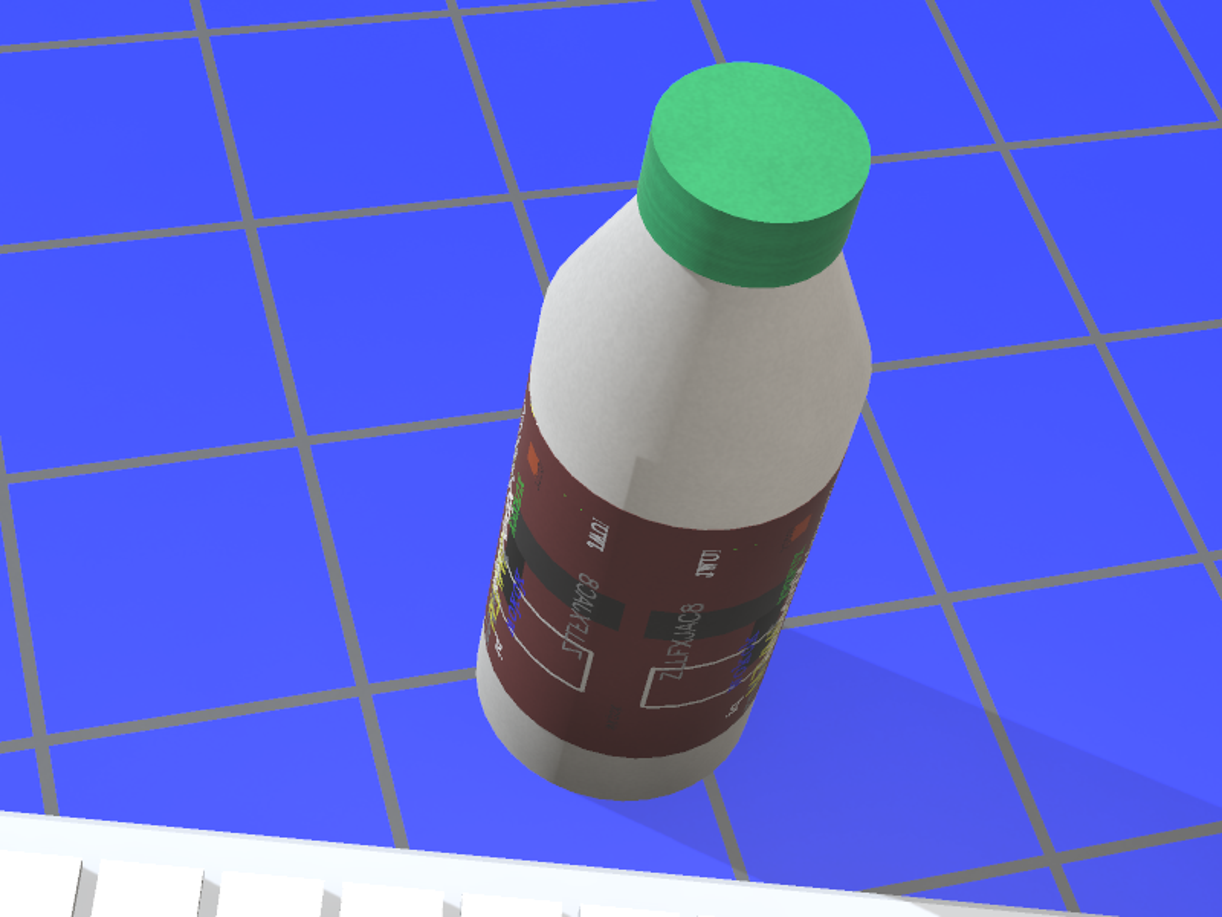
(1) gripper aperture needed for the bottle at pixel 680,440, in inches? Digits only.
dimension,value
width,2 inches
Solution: 2
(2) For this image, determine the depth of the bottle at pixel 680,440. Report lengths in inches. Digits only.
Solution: 13.9
